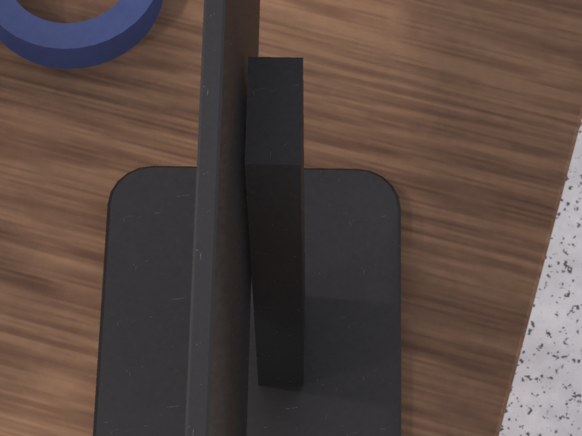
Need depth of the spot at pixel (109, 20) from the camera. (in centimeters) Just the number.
129.7
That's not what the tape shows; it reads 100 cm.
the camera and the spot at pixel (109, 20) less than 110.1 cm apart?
Yes
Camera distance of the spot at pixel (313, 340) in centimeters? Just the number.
94.2
